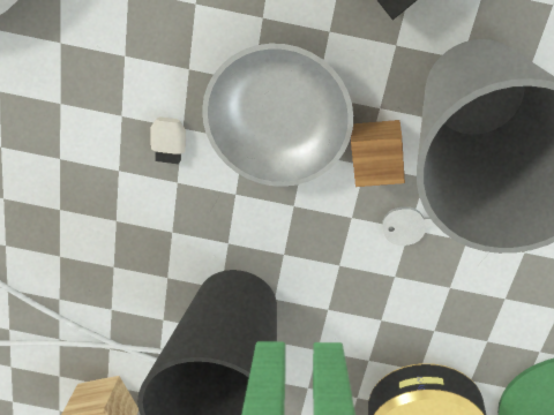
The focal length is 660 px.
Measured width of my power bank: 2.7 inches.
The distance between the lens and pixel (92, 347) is 19.9 inches.
